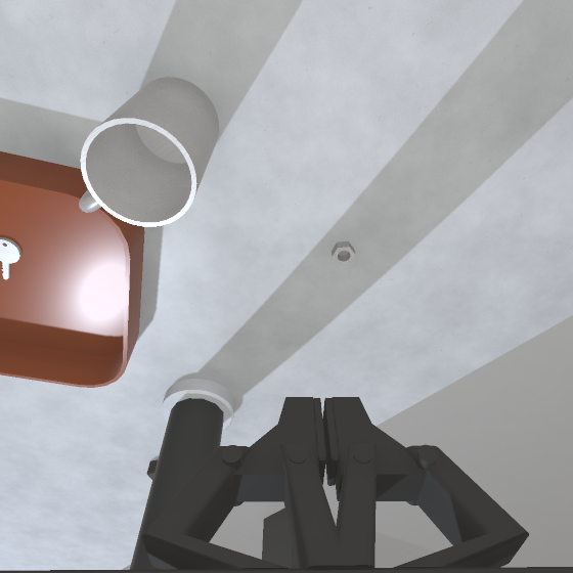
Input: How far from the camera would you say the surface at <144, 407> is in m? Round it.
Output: 0.56
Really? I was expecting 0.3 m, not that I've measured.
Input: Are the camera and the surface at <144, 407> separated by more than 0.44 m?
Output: yes
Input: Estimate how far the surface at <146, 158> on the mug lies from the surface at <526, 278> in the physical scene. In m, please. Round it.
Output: 0.38
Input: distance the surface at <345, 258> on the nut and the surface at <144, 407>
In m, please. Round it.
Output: 0.33
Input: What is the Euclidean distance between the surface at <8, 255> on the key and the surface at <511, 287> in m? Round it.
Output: 0.5
